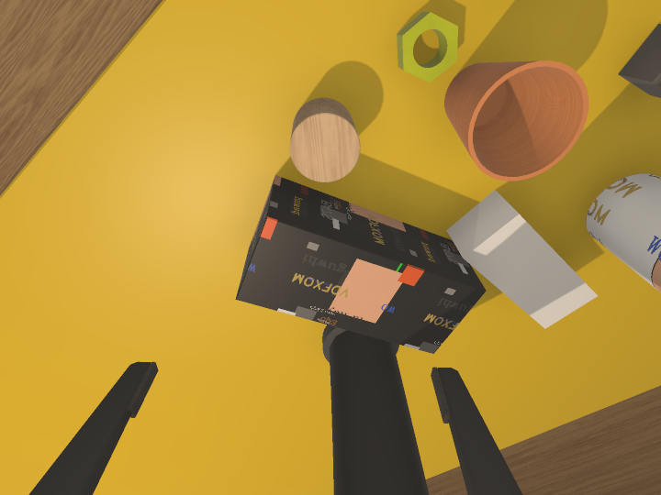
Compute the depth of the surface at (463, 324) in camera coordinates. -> 441 mm
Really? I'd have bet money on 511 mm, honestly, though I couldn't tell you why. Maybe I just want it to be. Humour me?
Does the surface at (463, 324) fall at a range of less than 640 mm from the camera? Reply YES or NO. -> YES
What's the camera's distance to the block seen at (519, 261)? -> 332 mm
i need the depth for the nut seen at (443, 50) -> 266 mm
